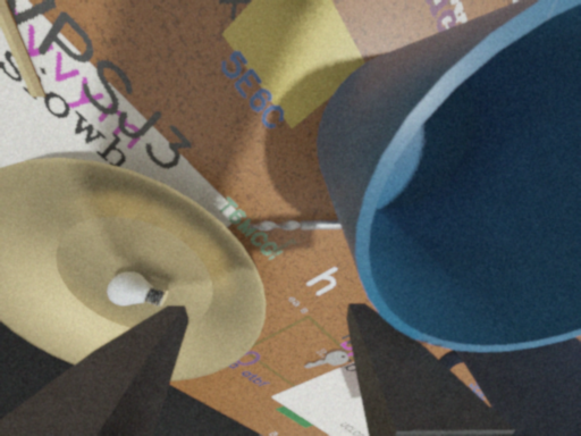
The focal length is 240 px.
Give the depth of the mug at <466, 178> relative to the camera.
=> 131 millimeters
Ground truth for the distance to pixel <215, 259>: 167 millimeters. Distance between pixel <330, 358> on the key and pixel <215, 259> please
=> 153 millimeters
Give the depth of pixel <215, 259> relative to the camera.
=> 167 millimeters
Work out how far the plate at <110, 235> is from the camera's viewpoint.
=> 164 millimeters
